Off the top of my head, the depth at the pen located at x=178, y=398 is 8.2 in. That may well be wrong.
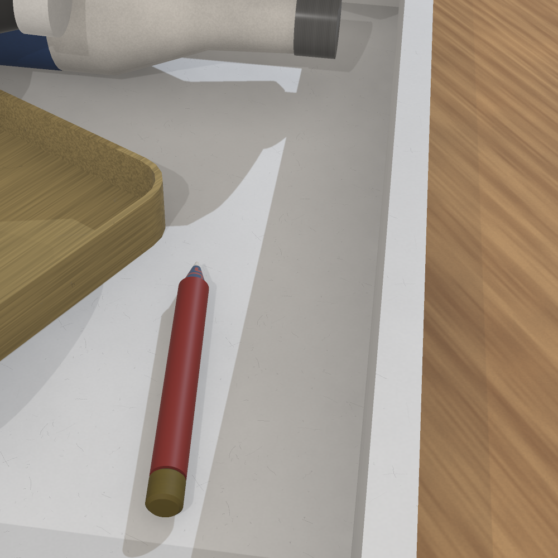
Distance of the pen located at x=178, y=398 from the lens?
about 11.1 in
